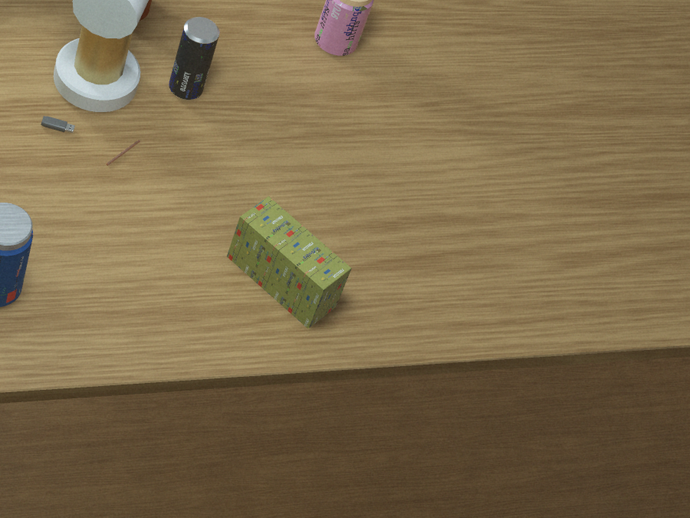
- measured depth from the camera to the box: 280 cm
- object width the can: 5 cm
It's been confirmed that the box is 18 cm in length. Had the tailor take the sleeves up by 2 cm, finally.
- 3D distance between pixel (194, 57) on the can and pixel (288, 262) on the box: 37 cm
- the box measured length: 18 cm
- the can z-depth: 295 cm
